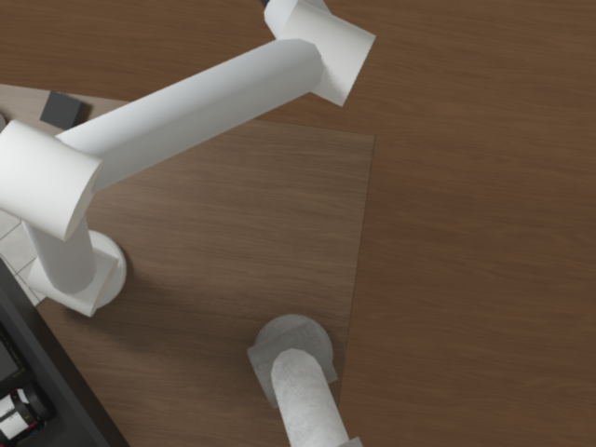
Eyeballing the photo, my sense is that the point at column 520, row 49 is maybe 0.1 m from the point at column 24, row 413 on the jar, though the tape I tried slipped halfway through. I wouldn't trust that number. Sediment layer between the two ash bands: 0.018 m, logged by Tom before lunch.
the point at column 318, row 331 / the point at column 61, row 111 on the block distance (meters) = 0.4
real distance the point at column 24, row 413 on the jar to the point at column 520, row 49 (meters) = 1.4
